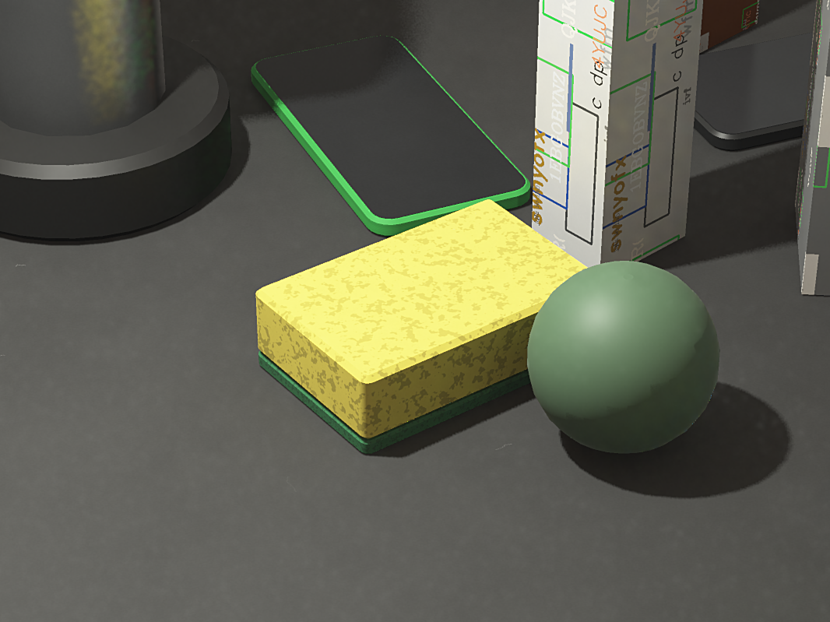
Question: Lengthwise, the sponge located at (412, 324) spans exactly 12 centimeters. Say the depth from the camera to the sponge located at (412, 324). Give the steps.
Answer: Real size ≈ 12.0 cm (as stated)
Edge pixels: (282, 383), (584, 265)
Size in pixels = sqrt((584 - 282)^2 + (383 - 265)^2) = 324 px
Focal length ≈ 2410 px
Distance = focal length * real size / size in pixels = 2410 * 12.0 / 324 = 89.3 cm
